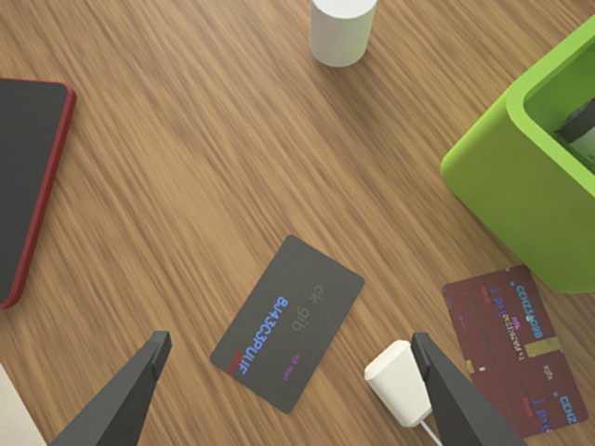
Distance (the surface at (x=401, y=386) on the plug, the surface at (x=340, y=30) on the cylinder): 20.2cm
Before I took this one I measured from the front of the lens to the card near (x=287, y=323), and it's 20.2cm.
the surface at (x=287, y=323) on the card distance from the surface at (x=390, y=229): 8.3cm
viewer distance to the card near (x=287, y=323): 20.2cm
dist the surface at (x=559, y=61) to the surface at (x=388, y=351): 15.9cm
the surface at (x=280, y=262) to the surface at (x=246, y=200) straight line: 4.5cm
